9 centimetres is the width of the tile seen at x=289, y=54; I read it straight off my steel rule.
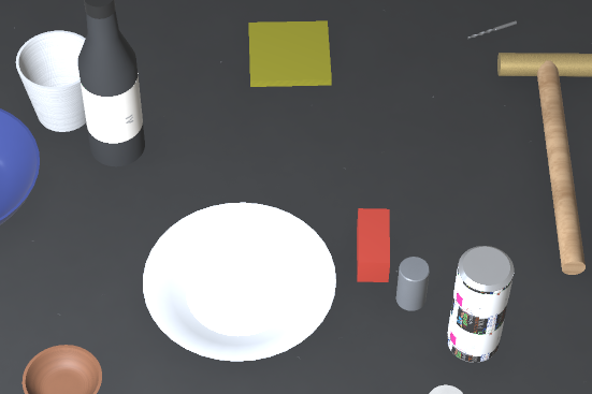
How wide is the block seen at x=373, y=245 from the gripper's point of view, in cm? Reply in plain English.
3 centimetres

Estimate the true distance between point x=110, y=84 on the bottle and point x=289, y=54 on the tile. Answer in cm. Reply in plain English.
27 centimetres

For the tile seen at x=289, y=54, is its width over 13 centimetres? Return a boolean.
false

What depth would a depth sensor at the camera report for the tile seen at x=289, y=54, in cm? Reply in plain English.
That's 178 centimetres.

